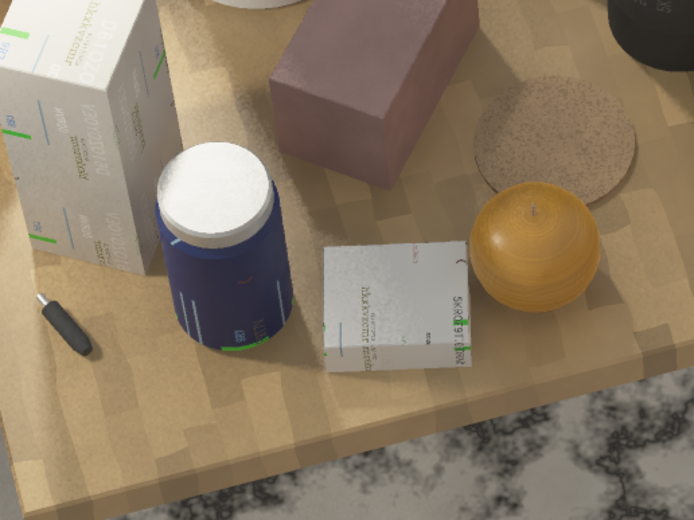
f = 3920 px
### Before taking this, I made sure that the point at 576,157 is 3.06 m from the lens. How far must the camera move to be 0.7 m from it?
2.36 m

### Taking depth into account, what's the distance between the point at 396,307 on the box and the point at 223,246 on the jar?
0.16 m

